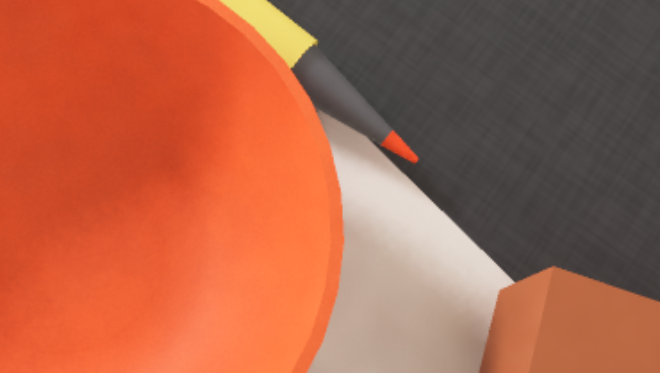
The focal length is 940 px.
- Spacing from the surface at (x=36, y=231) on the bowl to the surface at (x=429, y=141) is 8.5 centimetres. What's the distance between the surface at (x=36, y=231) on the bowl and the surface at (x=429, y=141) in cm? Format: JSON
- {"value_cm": 8.5}
